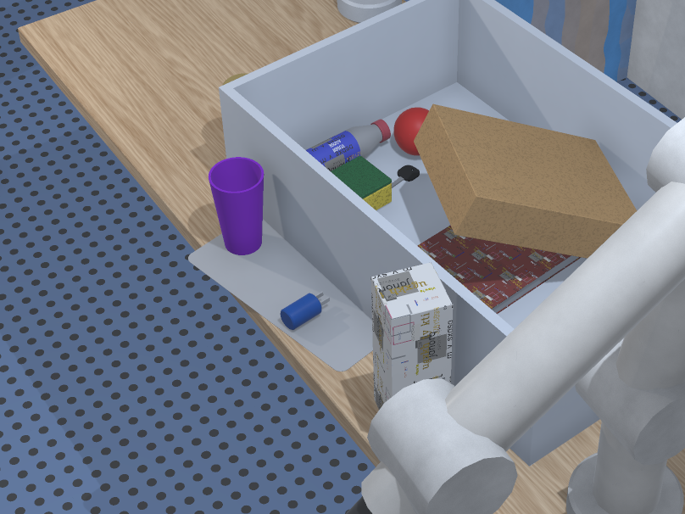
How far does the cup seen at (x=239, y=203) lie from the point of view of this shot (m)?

1.82 m

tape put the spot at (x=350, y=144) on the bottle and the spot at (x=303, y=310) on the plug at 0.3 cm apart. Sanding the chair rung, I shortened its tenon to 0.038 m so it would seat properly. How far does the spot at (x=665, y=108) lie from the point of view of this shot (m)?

3.46 m

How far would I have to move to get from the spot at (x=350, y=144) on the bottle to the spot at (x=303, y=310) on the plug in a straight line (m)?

It looks closer to 0.3 m, so I'd double-check that 0.3 cm.

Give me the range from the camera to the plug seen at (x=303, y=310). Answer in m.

1.79 m

